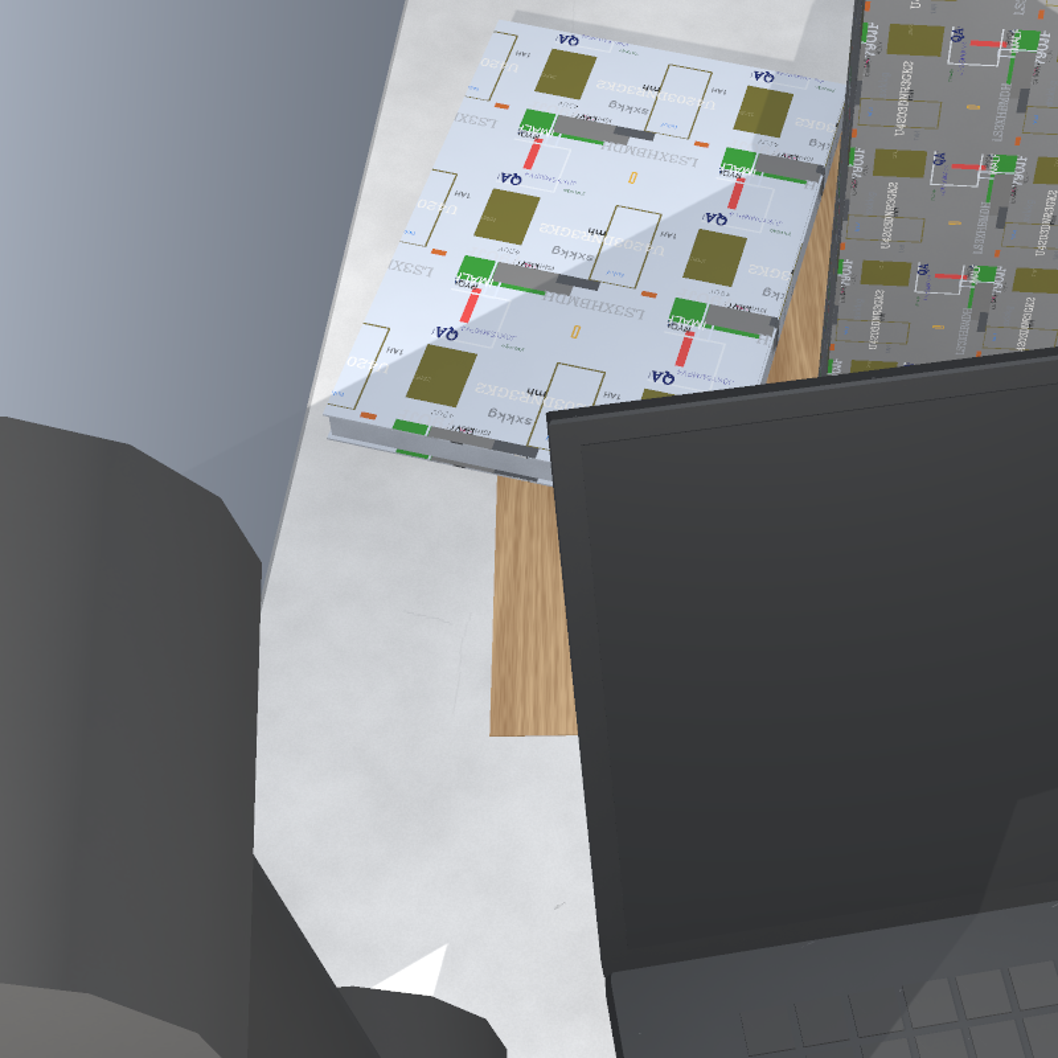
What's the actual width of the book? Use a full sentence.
The width across the book works out to 17cm.
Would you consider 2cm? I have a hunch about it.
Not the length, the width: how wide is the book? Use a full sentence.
The book has a width of 17cm.
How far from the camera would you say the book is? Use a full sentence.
Seen from the camera, the book lies at a depth of 97.5cm.
